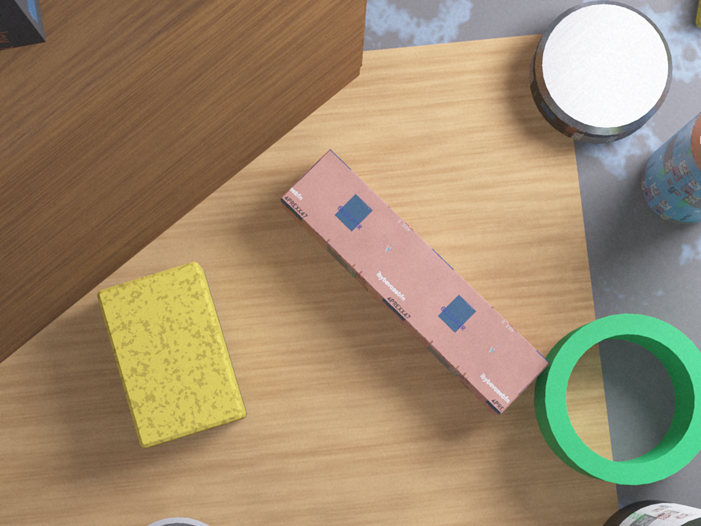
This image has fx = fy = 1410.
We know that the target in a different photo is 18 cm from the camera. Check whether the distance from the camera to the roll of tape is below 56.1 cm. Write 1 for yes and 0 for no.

0

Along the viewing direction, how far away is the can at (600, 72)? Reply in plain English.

Around 86.5 cm.

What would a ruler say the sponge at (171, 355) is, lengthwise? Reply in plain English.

Probably 9.8 cm.

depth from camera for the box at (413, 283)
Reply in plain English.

It's roughly 84.5 cm from the lens.

